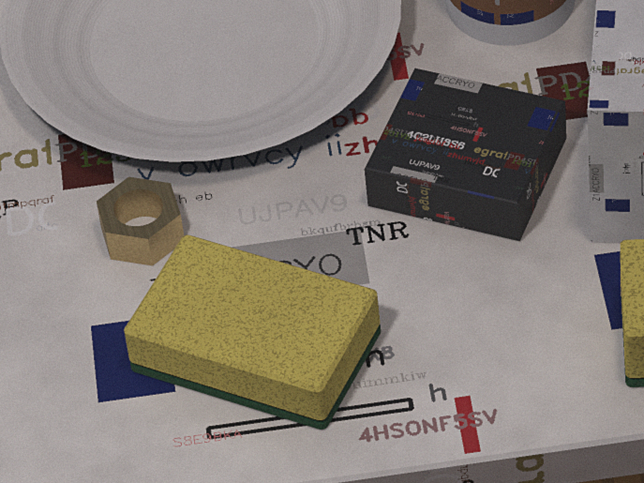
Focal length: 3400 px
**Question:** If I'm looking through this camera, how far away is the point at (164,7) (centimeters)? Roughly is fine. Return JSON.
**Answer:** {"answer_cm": 182}

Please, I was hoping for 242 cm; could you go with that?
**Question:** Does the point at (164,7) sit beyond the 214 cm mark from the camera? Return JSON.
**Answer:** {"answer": false}

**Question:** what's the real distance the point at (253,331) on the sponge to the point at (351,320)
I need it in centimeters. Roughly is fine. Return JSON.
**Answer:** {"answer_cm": 5}

